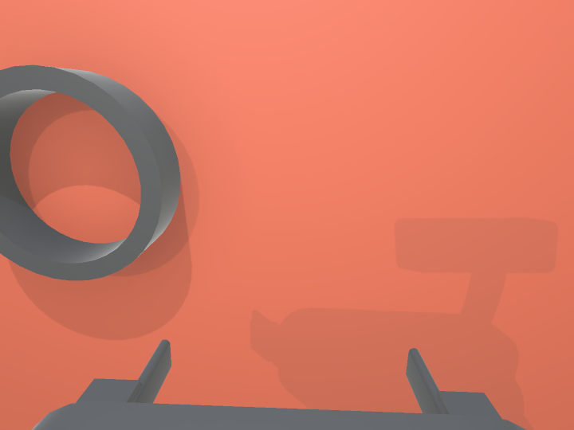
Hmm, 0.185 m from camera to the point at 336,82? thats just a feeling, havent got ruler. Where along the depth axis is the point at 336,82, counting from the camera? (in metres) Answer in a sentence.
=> The z-distance from the camera to the point at 336,82 is 0.161 meters.
